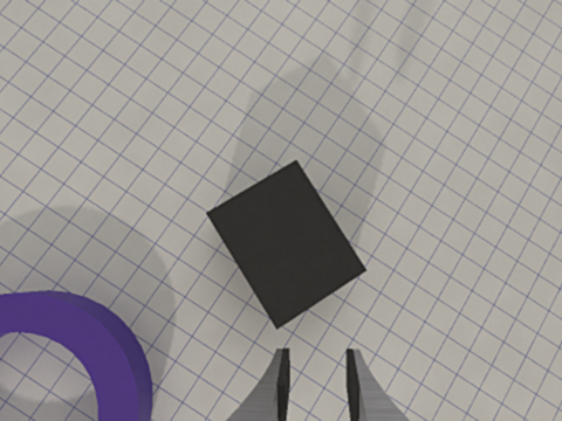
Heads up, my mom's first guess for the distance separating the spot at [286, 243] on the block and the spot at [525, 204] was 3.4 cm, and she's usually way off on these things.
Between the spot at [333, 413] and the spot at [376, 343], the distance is 4.2 cm.
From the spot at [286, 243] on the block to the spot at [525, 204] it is 14.9 cm.
